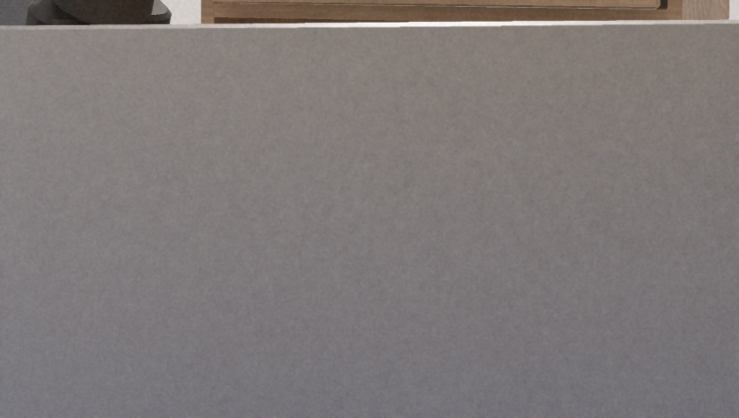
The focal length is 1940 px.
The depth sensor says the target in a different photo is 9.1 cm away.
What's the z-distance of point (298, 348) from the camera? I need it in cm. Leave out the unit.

58.7

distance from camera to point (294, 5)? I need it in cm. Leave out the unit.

117.8

